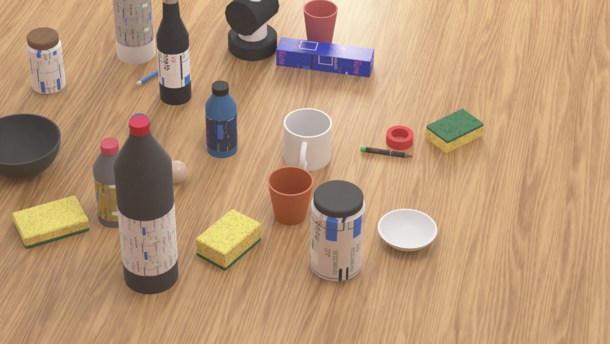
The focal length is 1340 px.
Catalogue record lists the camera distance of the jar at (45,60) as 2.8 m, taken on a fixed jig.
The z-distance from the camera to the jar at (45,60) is 2.8 m.
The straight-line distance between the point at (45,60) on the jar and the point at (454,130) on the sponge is 0.9 m.
